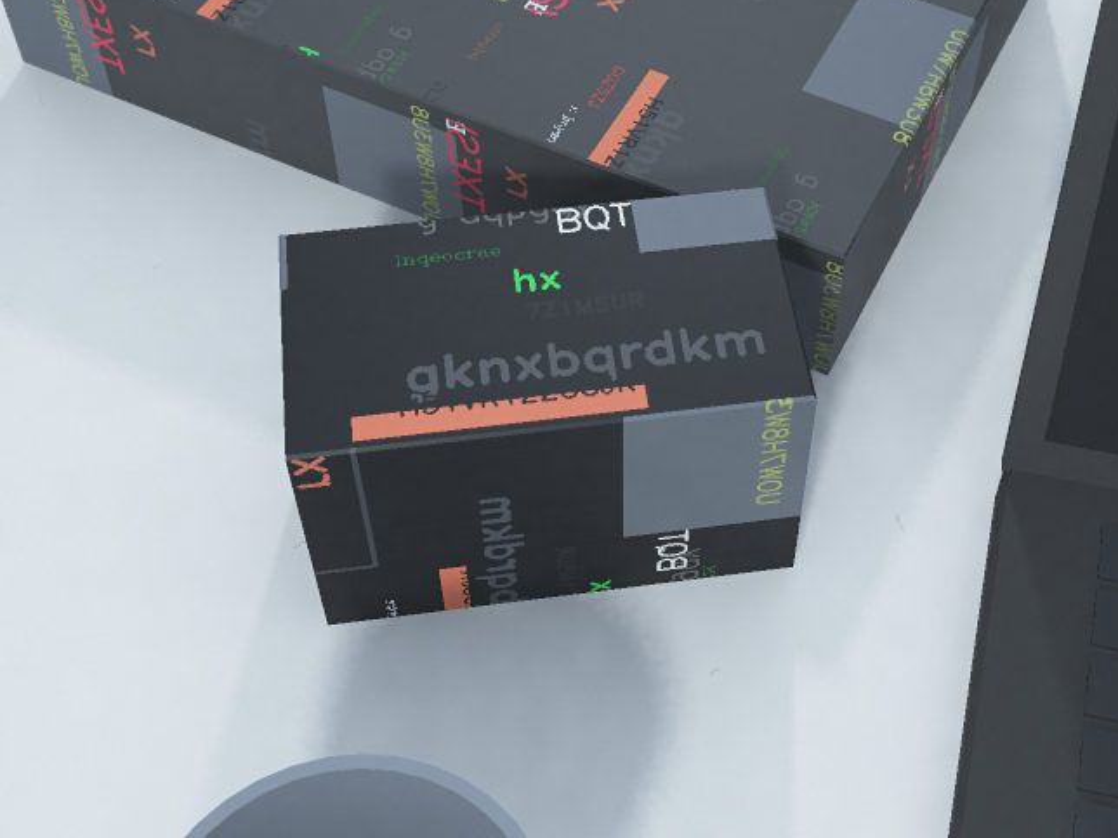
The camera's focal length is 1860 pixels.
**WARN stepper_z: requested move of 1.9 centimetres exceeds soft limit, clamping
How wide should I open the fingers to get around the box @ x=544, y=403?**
11.7 centimetres

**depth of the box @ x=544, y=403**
41.2 centimetres

